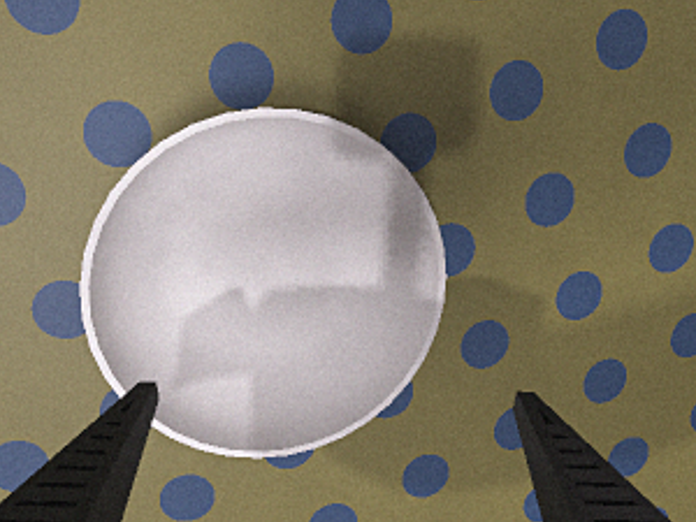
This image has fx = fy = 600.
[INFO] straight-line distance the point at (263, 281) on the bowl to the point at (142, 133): 0.08 m
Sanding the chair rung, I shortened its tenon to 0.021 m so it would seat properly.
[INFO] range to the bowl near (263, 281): 0.261 m
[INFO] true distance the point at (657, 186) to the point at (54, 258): 0.284 m
